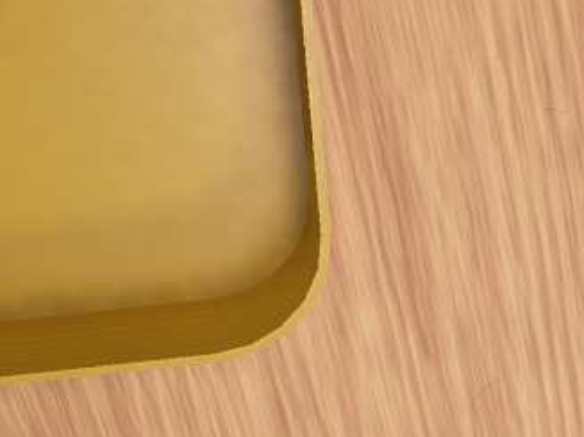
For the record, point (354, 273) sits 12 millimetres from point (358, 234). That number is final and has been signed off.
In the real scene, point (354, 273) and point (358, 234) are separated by 12 millimetres, point to point.
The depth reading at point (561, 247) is 317 millimetres.
